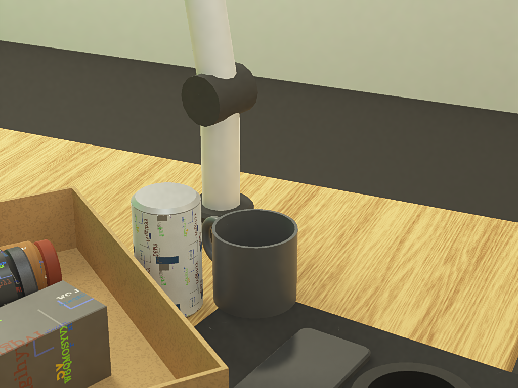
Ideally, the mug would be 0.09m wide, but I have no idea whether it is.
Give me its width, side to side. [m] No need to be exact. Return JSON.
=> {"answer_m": 0.08}
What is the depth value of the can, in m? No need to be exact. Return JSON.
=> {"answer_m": 1.03}
